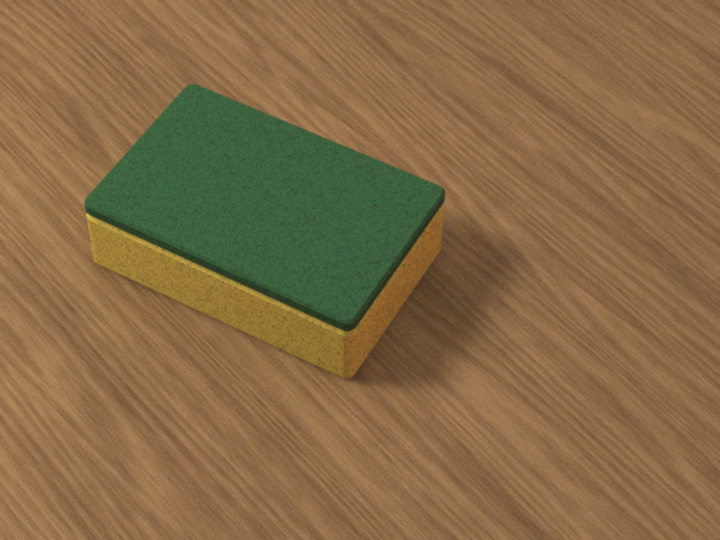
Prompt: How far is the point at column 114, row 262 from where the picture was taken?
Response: 24.4in.

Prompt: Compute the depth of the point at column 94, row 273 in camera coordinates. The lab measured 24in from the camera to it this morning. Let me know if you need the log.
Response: 24in.

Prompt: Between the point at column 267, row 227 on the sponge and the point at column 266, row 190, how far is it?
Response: 0.7in.

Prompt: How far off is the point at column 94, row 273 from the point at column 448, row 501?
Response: 6.3in.

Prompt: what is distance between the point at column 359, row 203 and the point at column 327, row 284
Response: 1.5in.

